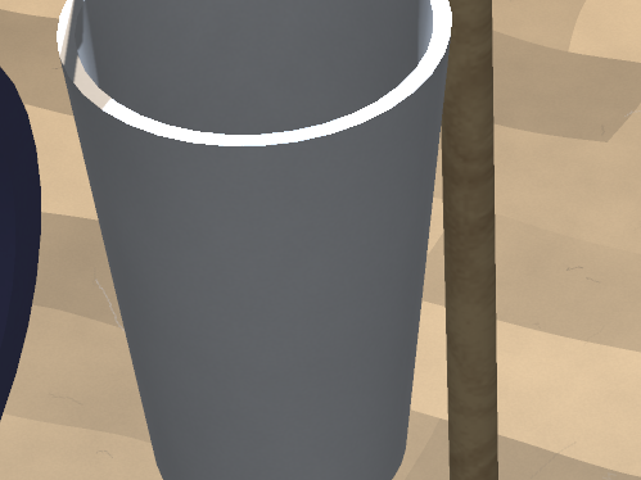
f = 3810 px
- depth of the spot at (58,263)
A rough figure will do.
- 117cm
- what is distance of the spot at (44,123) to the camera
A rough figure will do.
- 123cm
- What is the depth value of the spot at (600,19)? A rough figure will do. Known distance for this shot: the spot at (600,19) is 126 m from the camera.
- It looks closer to 126cm, so I'd double-check that 126 m.
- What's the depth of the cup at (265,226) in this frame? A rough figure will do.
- 63cm
